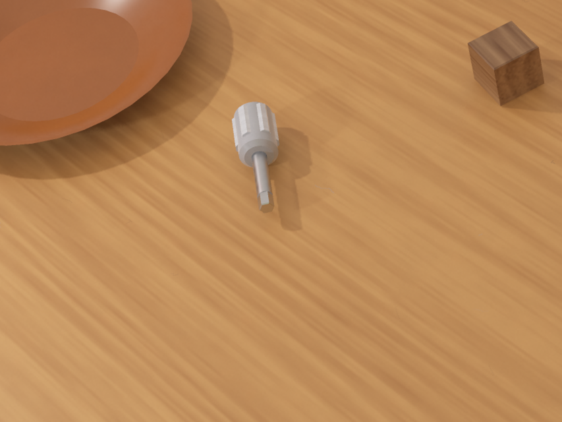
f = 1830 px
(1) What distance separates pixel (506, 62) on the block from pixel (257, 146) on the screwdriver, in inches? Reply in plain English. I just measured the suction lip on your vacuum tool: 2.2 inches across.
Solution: Roughly 6.2 inches.
